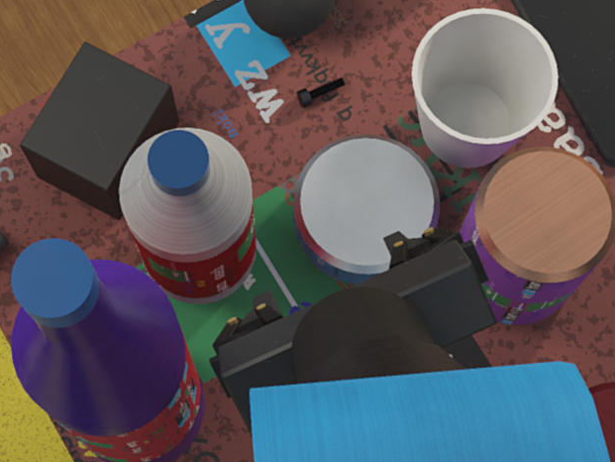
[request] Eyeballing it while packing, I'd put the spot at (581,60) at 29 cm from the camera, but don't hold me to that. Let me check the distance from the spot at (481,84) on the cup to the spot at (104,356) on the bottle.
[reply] Around 36.7 cm.
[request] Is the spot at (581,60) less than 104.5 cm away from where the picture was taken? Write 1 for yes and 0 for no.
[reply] 1
